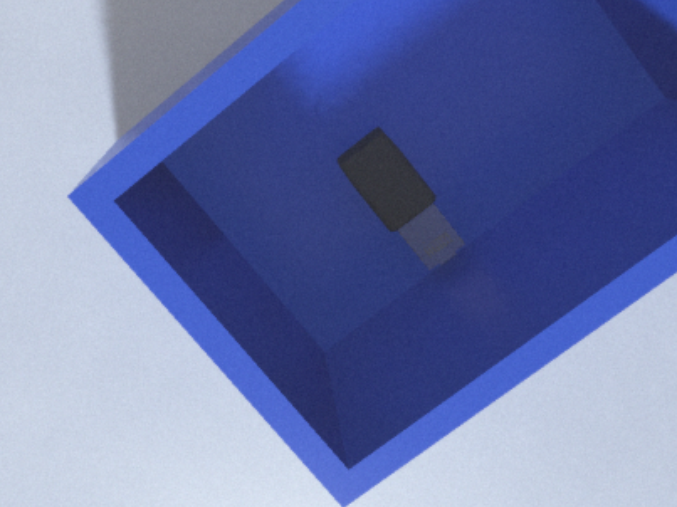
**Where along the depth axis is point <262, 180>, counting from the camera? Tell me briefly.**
About 25 centimetres.

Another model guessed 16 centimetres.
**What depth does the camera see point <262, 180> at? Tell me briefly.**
Around 25 centimetres.

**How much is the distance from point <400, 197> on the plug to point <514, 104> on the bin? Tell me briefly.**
About 4 centimetres, straight-line.

